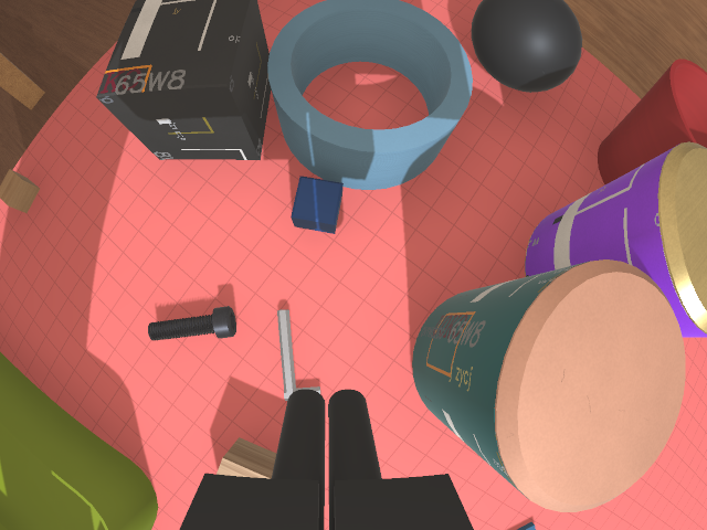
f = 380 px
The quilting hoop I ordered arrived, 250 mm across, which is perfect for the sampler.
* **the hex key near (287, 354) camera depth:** 182 mm
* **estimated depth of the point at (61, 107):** 200 mm
